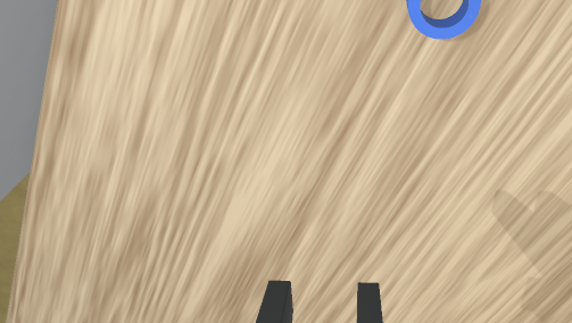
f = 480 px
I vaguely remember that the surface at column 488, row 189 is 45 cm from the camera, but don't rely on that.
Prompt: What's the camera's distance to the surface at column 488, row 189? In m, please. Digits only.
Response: 0.402

